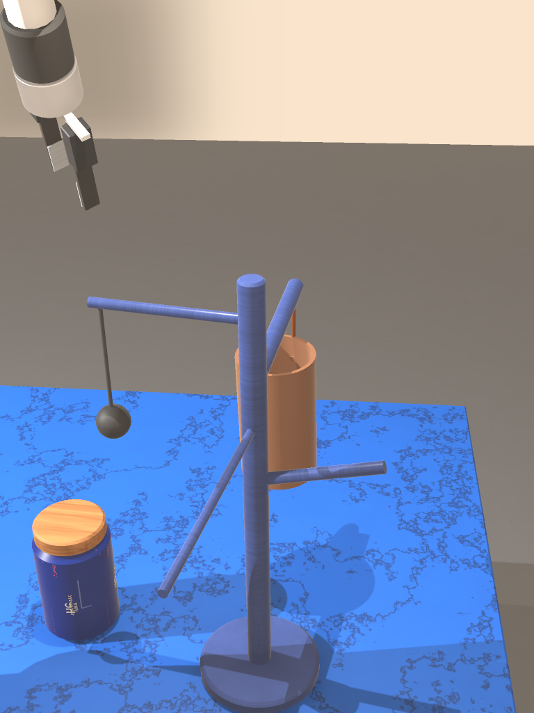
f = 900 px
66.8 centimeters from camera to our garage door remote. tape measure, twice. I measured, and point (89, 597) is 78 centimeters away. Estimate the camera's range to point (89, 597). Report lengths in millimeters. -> 780 mm.
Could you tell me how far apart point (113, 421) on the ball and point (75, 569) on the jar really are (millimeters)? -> 163 mm.
